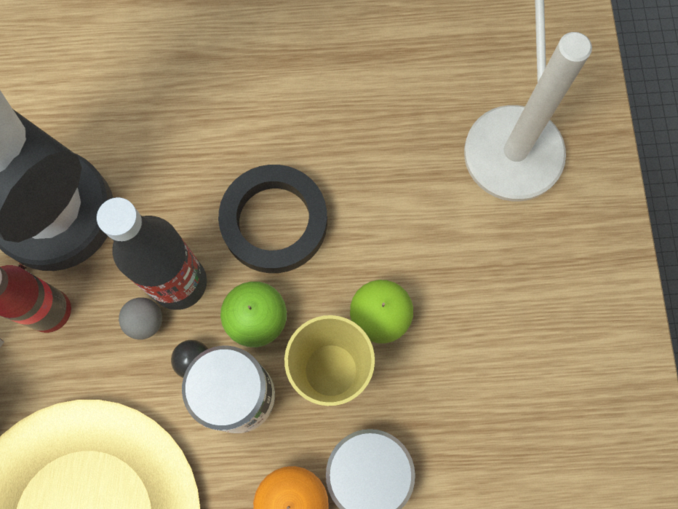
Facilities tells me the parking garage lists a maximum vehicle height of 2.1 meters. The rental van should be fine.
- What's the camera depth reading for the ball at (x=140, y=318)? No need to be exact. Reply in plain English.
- About 0.76 meters.
